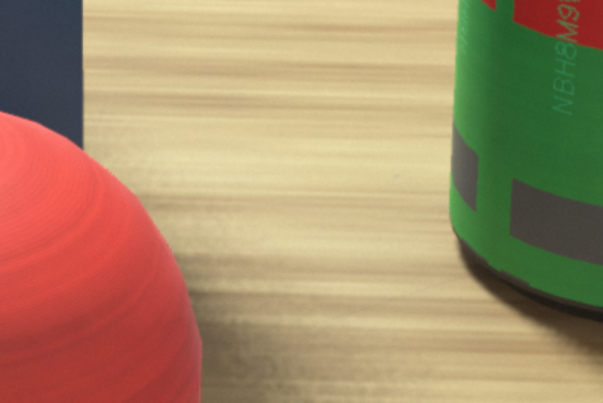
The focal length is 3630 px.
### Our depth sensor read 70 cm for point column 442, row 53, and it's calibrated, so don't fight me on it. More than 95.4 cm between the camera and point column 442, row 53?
No

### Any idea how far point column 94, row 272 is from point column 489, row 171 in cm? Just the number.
13.7

